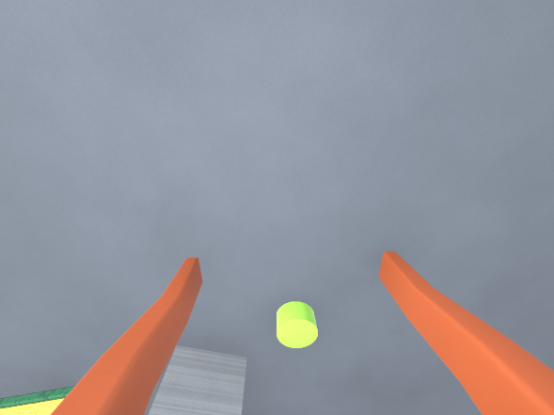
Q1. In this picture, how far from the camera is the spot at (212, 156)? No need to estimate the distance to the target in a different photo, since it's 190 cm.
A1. 9.4 cm

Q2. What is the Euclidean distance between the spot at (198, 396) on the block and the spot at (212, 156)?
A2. 12.2 cm

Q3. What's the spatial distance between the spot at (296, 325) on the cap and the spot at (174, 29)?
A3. 13.3 cm

